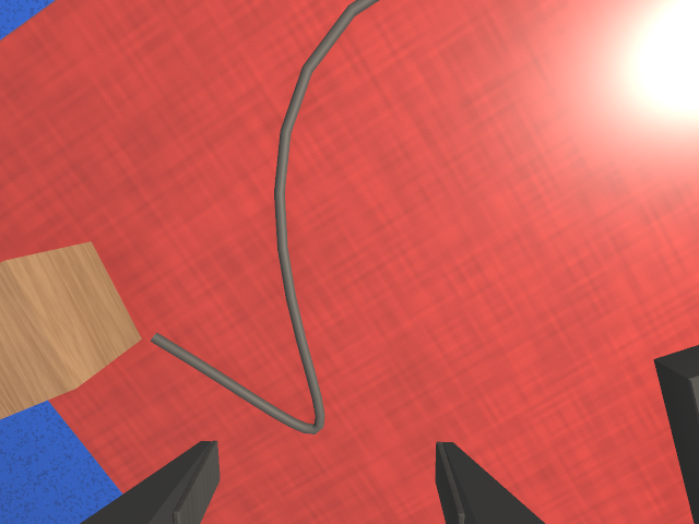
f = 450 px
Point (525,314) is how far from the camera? approximately 10.1 inches
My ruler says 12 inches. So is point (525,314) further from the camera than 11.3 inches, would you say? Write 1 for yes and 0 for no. 1
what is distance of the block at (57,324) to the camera approximately 9.3 inches
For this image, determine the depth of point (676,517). approximately 13.1 inches
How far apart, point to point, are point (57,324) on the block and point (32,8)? approximately 45.2 inches
